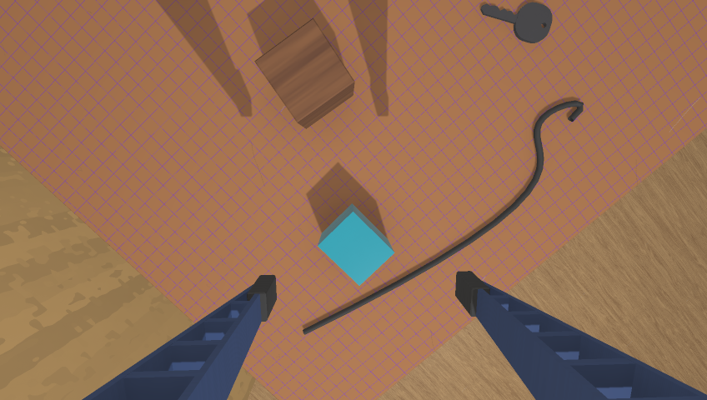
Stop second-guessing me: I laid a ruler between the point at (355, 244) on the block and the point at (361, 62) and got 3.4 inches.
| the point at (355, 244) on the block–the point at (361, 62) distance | 3.4 inches |
